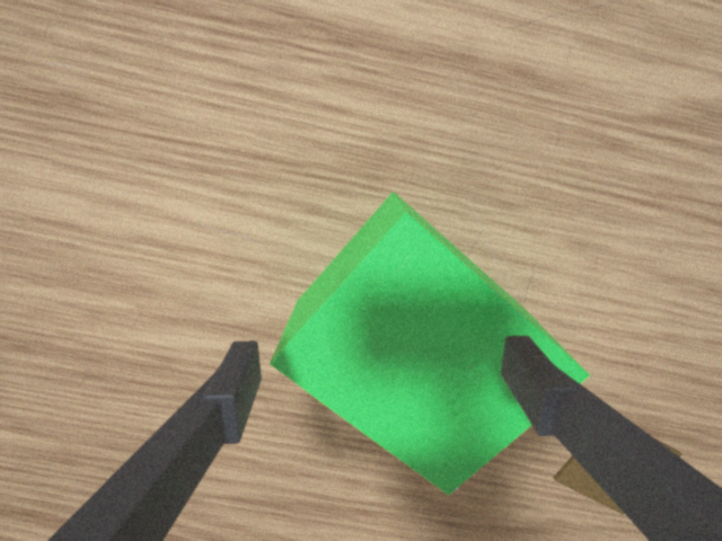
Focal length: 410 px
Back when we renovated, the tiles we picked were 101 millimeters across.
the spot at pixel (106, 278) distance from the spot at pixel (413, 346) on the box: 176 millimeters
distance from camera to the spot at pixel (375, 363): 158 millimeters
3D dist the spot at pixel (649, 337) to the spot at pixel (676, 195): 80 millimeters
